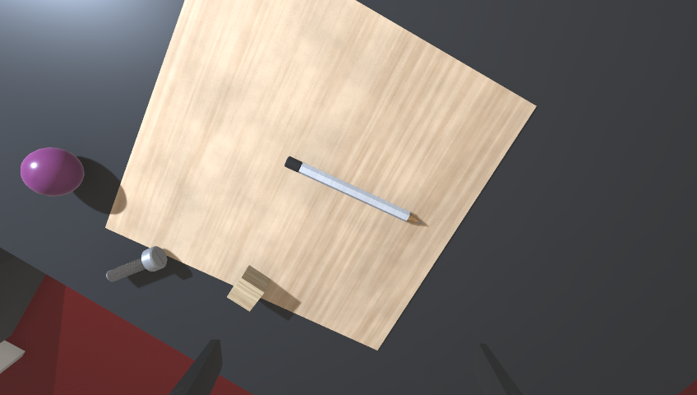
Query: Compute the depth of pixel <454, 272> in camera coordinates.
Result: 0.354m.
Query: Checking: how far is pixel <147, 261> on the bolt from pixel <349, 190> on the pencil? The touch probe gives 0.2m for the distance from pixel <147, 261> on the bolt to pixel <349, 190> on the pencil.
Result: 0.2m.
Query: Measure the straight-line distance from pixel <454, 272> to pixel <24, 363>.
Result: 1.83m.
